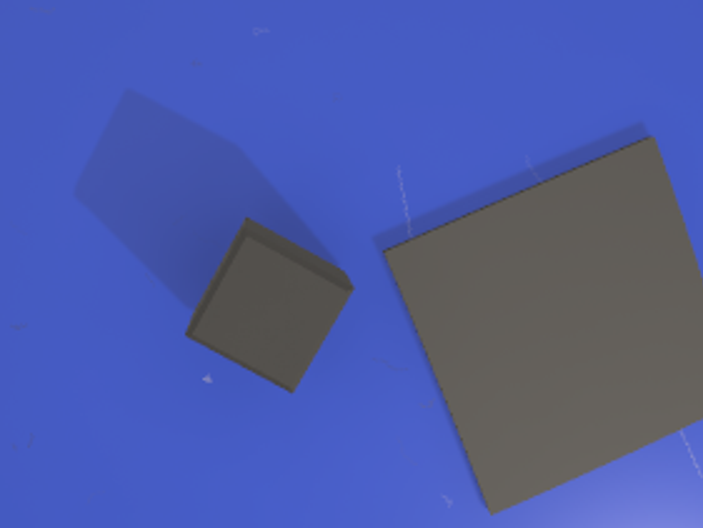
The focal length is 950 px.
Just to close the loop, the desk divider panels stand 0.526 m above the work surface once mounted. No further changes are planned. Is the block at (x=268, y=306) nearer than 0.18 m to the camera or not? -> no
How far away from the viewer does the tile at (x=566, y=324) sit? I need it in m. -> 0.258
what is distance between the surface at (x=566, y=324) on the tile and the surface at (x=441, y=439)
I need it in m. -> 0.048
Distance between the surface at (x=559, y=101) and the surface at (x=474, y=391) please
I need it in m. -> 0.082
